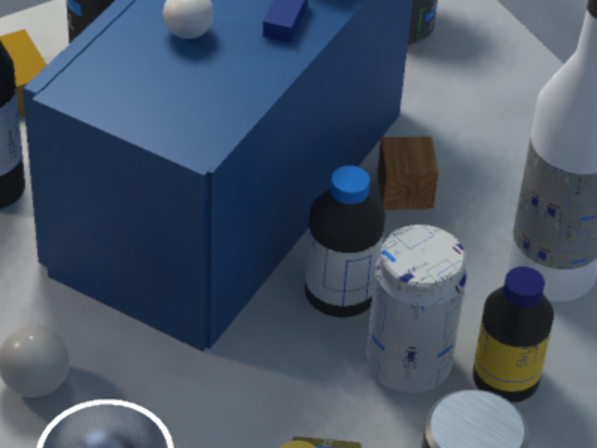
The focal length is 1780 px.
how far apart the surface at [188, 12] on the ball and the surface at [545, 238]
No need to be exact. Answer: 0.3 m
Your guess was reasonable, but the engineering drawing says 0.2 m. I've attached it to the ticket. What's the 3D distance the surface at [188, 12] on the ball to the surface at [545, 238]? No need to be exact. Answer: 0.2 m
